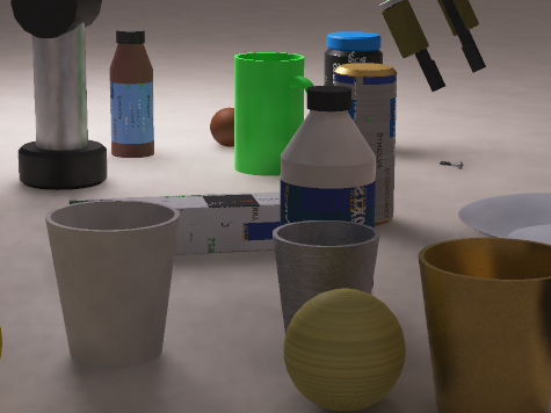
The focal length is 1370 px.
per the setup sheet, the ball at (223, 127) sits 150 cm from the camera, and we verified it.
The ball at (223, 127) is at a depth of 150 cm.
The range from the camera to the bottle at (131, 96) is 143.6 cm.
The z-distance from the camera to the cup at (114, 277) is 81.1 cm.
